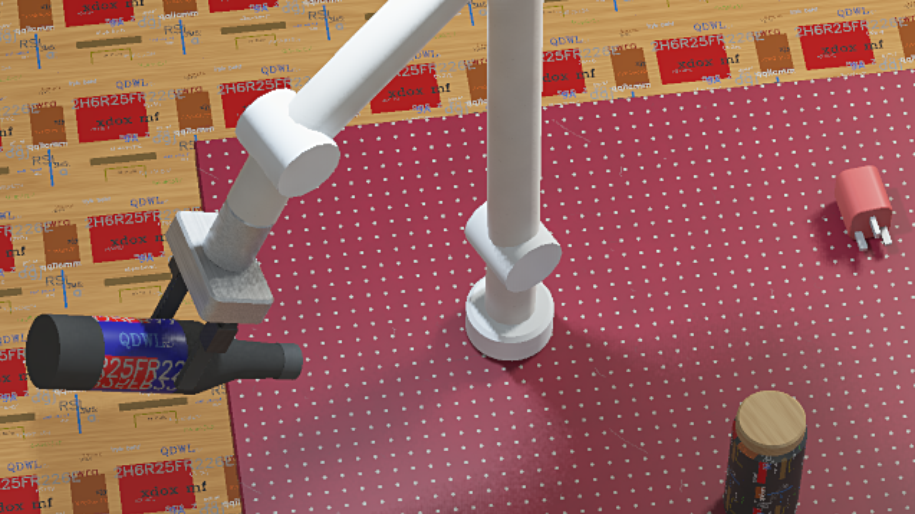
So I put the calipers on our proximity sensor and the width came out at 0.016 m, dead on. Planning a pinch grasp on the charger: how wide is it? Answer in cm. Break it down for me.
Depth: about 424.0 cm
Endpoints: (843, 216), (888, 201)
Span in the image = sqrt((888 - 843)^2 + (216 - 201)^2) = 47 px
Focal length: about 4890 px
True span = depth * span in the image / focal length = 424.0 * 47 / 4890 = 4.1 cm
